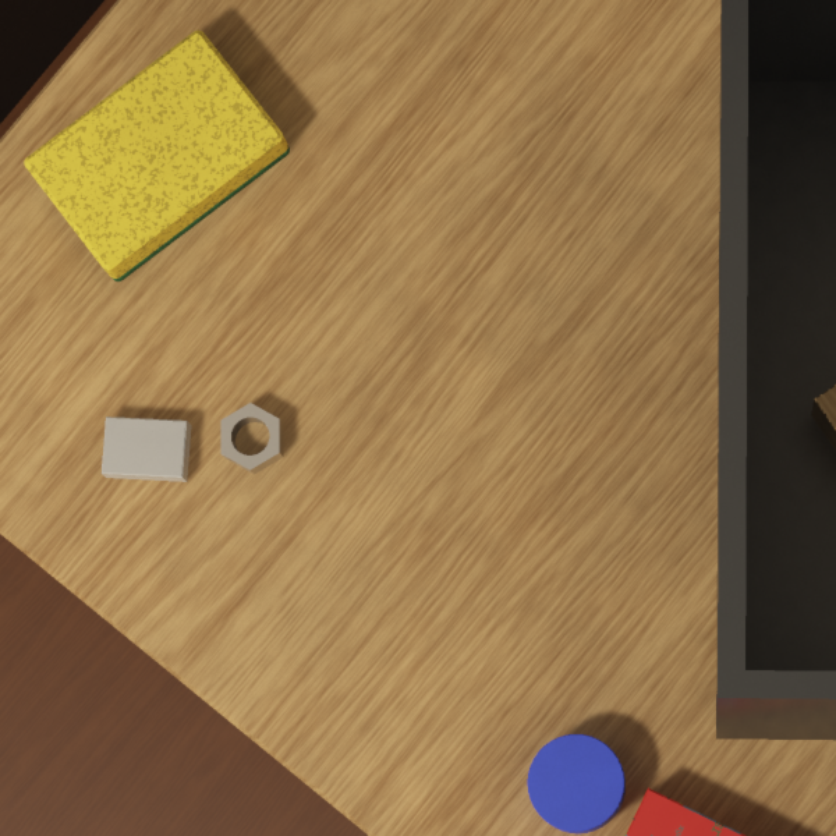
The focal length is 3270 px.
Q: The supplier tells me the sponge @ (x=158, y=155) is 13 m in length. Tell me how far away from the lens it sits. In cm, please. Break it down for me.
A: 13 m can't be right, so I'll go by the picture.
True span ≈ 9.7 cm
Edge pixels: (69, 222), (247, 88)
Span in the image = √((247 − 69)² + (222 − 88)²) = 223 px
Depth = focal length × true span / span in the image = 3270 × 9.7 / 223 = 142.2 cm
